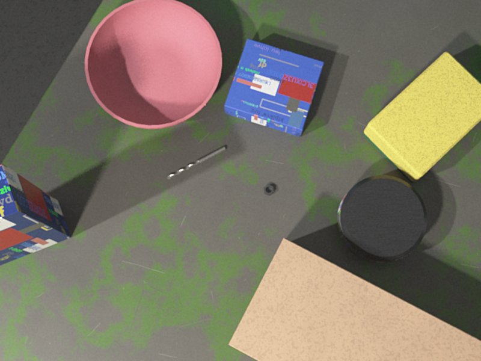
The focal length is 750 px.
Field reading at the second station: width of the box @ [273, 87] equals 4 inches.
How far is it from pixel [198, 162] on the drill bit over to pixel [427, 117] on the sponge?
approx. 11.5 inches
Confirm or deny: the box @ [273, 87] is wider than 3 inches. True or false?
true
